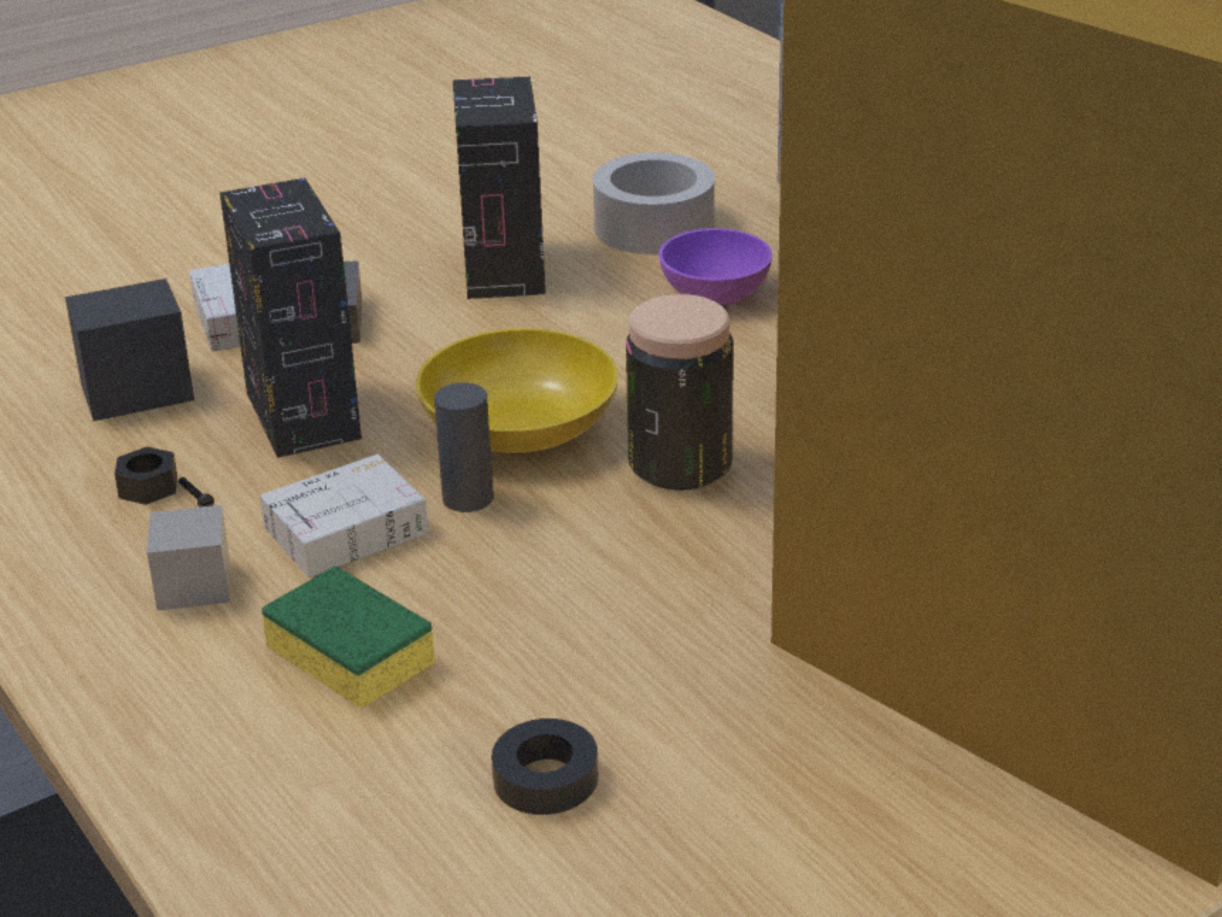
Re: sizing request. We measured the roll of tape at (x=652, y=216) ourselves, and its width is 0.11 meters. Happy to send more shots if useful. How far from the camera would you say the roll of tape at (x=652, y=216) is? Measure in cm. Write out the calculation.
Actual size = 11.0 cm (from the question)
Edge pixels: (593, 203), (714, 203)
Apparent size = 714 − 593 = 121 px
Focal length ≈ 1990 px
Distance = focal length × actual size / apparent size = 1990 × 11.0 / 121 = 180.9 cm
